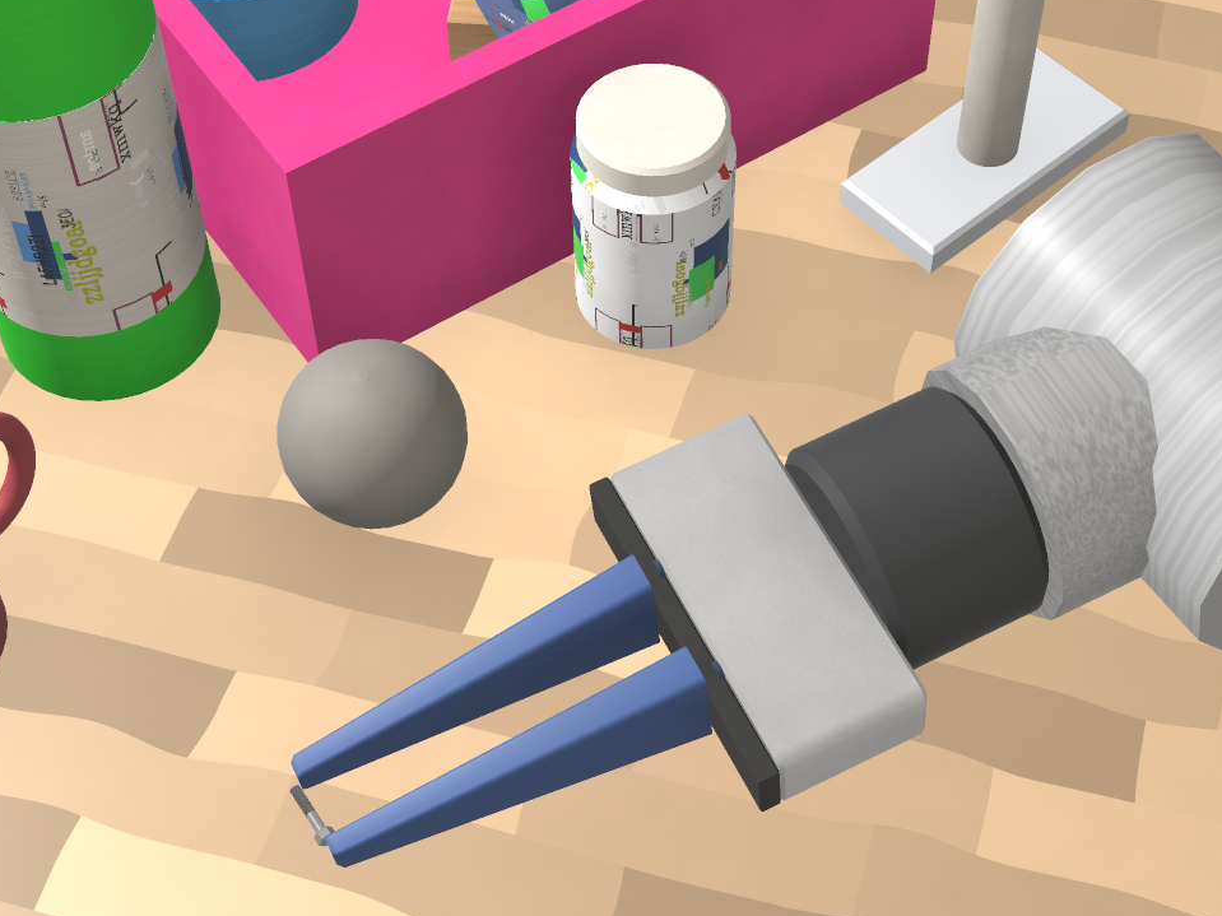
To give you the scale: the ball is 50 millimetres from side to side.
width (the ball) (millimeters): 50
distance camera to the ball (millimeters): 617
